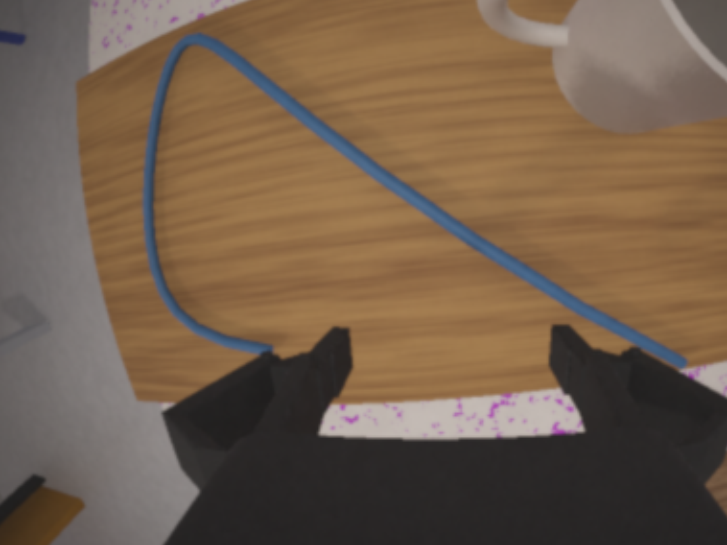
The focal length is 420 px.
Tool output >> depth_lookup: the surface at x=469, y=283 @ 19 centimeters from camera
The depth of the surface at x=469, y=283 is 19 centimeters.
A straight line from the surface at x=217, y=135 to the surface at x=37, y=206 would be 188.5 centimeters long.
